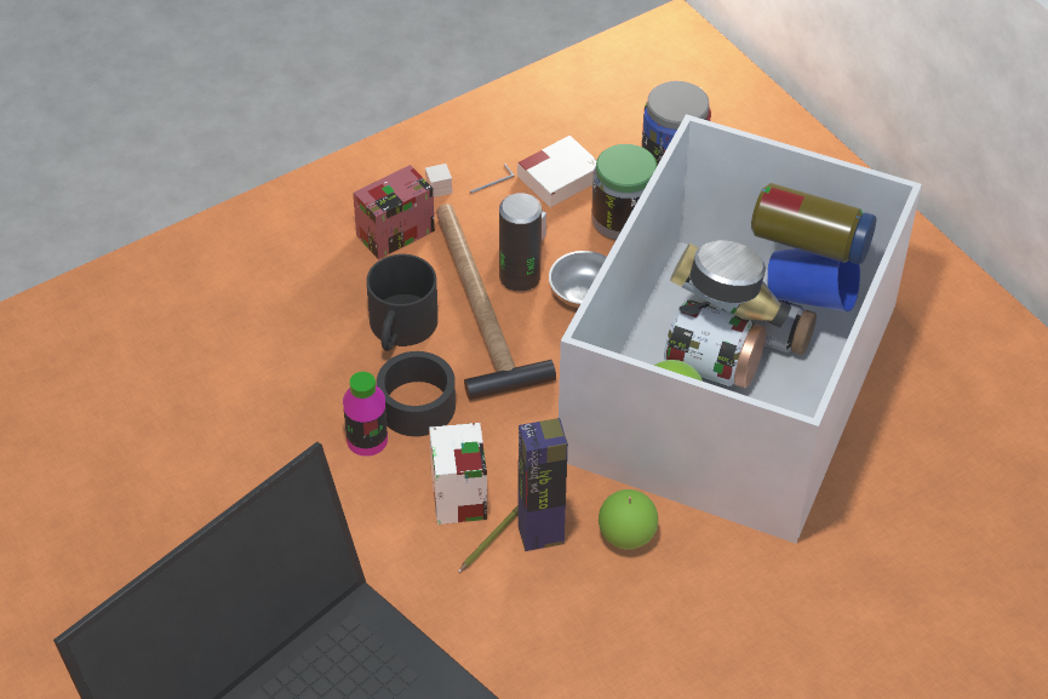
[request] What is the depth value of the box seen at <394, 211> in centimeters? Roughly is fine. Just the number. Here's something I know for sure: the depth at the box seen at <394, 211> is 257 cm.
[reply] 257
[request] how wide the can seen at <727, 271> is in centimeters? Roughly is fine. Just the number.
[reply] 8
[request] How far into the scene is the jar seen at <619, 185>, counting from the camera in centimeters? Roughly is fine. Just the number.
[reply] 256
